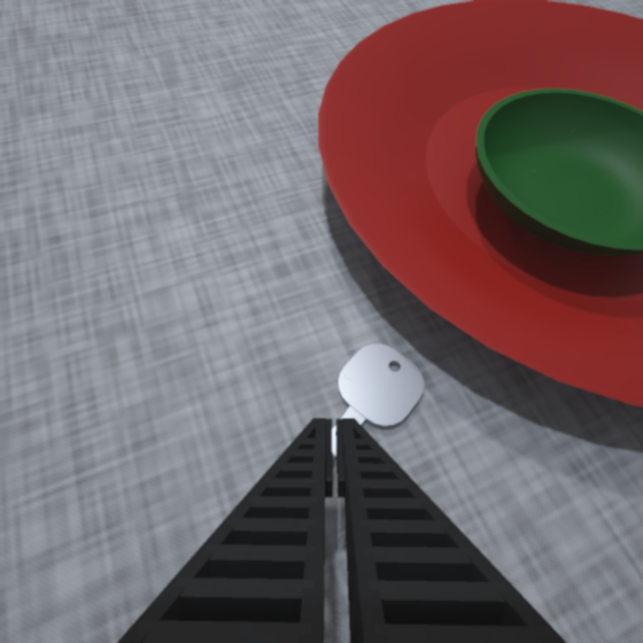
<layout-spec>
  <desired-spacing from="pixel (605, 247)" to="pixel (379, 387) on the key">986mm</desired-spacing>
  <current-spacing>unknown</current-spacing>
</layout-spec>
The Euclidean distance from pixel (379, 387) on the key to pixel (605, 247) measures 88mm.
